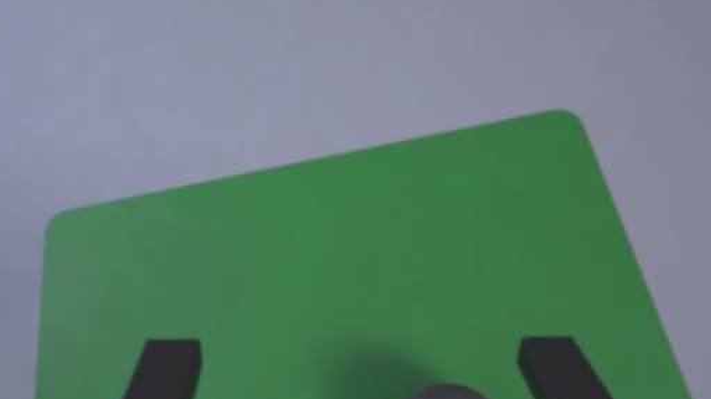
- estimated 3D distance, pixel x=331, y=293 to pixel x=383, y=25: 14.5cm
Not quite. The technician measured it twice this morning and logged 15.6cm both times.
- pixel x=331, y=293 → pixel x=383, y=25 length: 15.6cm
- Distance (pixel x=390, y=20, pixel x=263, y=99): 8.5cm
